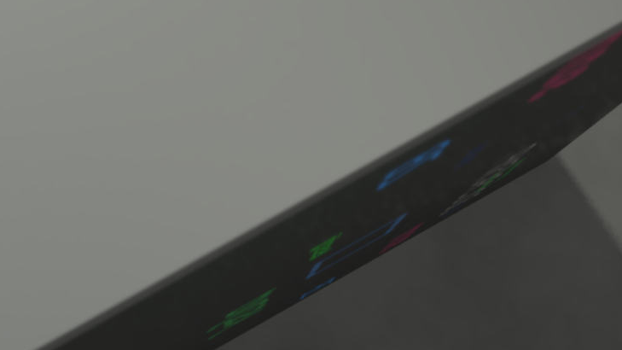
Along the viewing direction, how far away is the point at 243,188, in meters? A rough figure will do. 0.16
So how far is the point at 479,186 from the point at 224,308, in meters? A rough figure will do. 0.09
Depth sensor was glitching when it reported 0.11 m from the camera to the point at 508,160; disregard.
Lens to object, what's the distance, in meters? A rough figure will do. 0.29
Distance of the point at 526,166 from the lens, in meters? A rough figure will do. 0.35
